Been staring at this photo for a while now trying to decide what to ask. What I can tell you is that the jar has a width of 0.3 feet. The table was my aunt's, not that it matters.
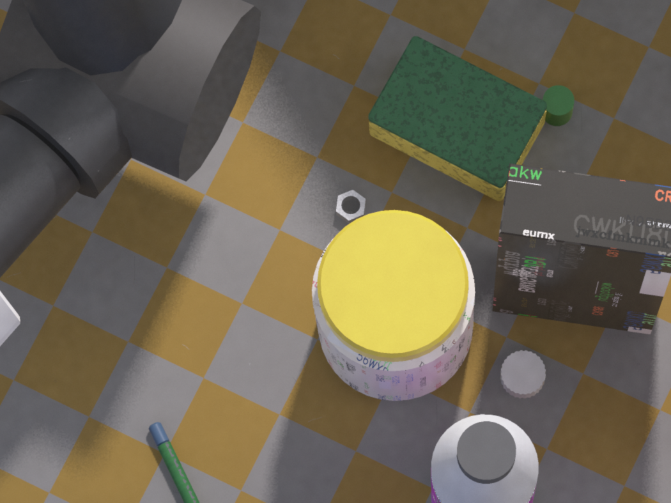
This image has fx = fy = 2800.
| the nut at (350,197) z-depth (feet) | 5.6 |
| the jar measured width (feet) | 0.3 |
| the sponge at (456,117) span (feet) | 0.3 |
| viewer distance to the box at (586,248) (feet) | 5 |
